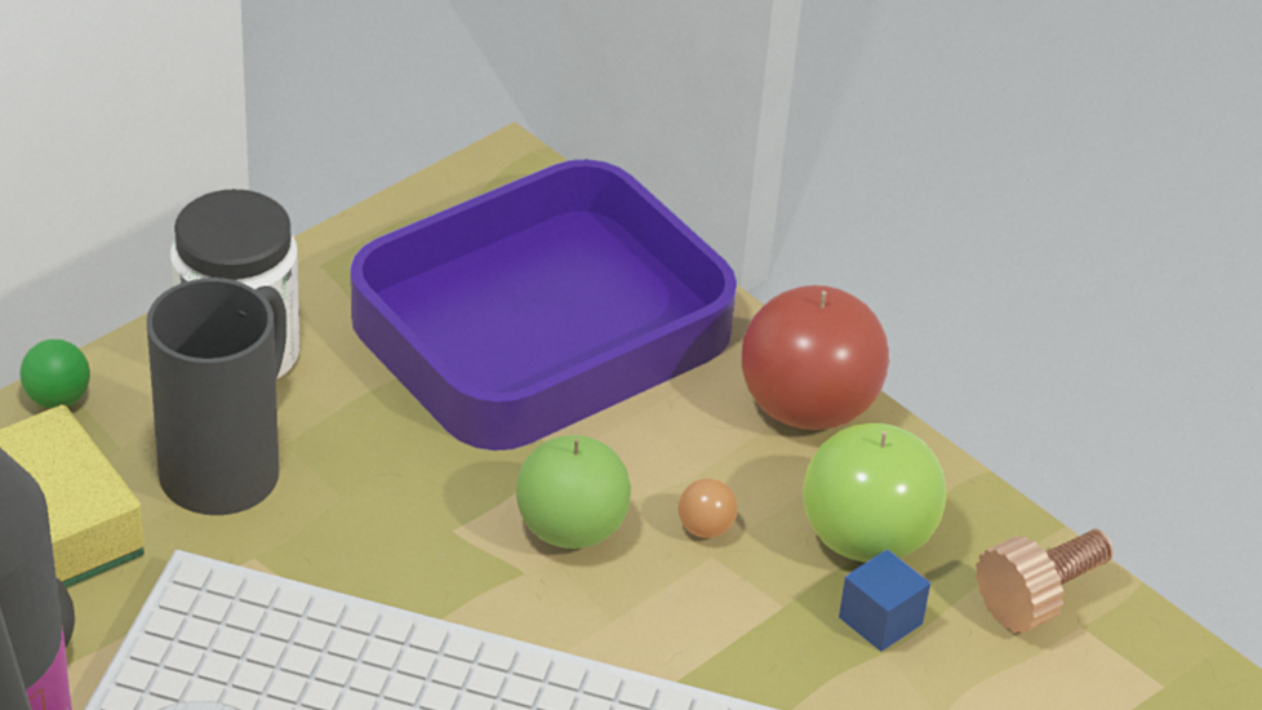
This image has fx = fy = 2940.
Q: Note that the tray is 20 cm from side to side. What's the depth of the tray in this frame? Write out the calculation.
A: Real size ≈ 20.0 cm (given)
Edge pixels: (390, 370), (693, 231)
Apparent size = √((693 − 390)² + (370 − 231)²) = 333 px
Distance = focal length × real size / apparent size = 2940 × 20.0 / 333 = 176.6 cm
